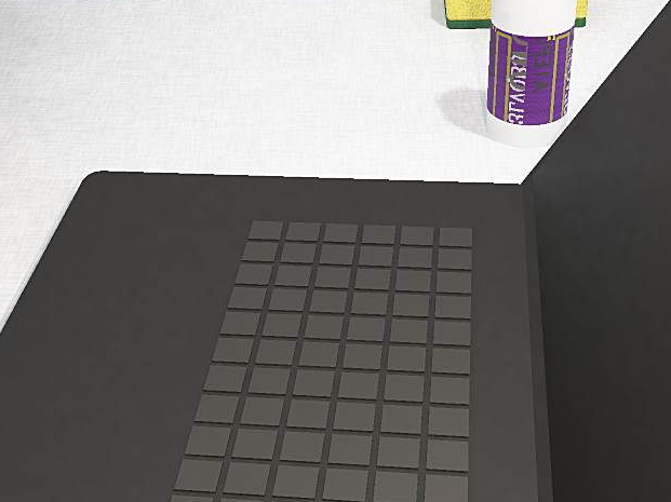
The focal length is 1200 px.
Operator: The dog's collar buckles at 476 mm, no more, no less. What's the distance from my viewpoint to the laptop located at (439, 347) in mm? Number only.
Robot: 529
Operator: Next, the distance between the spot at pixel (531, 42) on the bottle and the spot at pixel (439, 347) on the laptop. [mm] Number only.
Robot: 210
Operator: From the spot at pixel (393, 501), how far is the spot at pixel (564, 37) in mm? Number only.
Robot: 312
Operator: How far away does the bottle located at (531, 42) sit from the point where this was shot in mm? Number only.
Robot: 655
